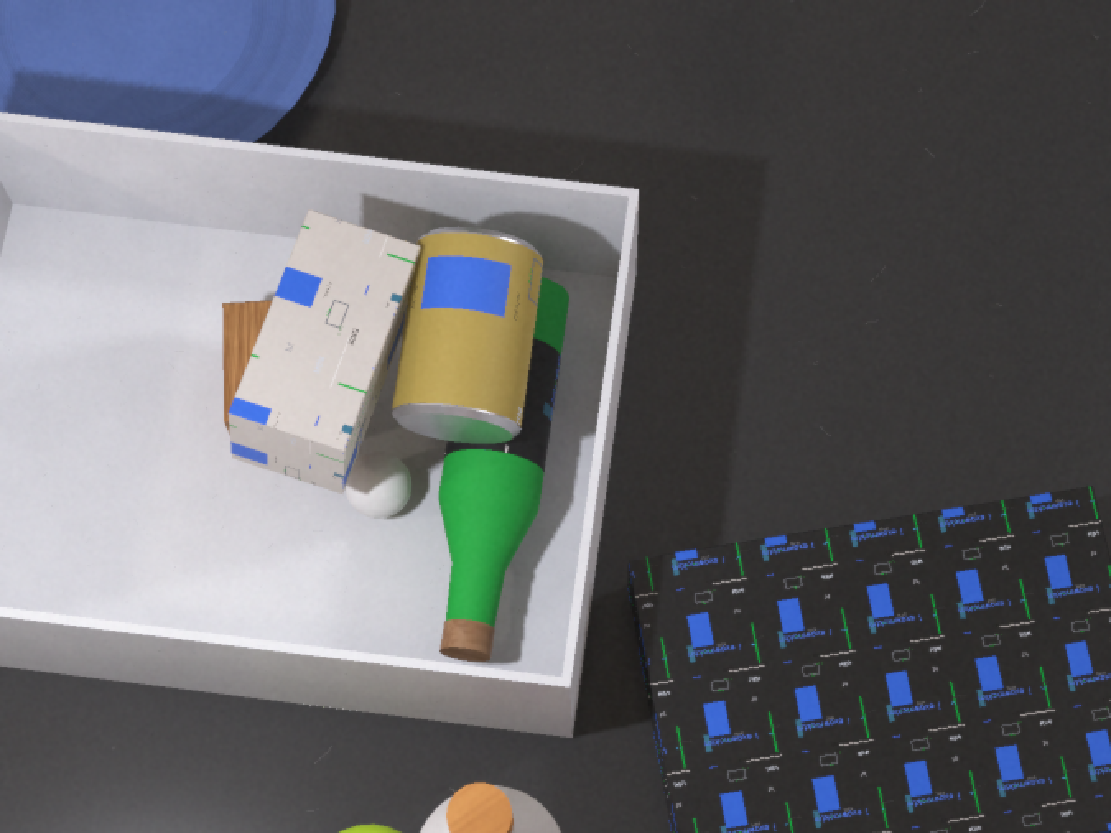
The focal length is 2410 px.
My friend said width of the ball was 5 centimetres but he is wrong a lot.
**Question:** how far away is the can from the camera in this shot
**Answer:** Around 135 centimetres.

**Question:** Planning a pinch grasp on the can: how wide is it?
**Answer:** Maybe 7 centimetres.

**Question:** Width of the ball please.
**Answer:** Looks like 4 centimetres.

